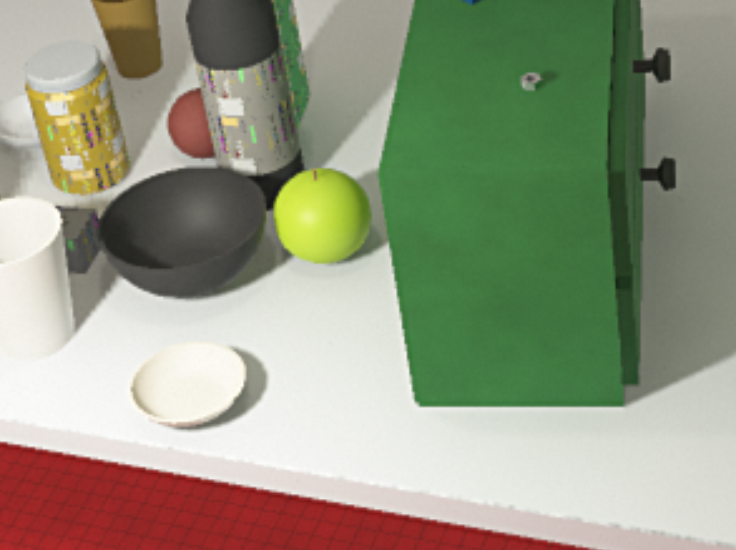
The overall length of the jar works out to 0.5ft.
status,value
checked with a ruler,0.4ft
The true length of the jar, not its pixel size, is 0.4ft.
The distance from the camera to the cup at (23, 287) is 4.2ft.
